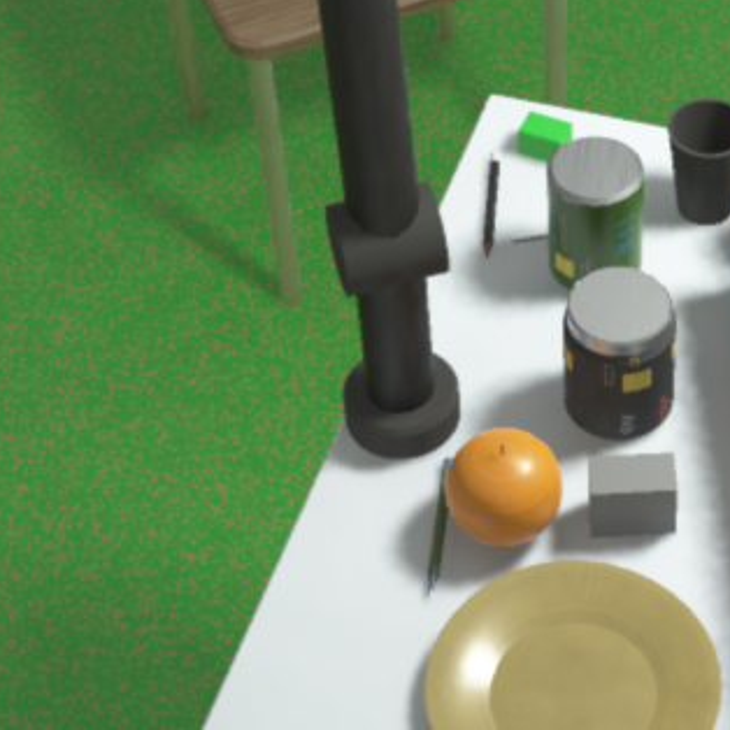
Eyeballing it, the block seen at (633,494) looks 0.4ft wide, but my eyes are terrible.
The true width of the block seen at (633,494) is 0.2ft.
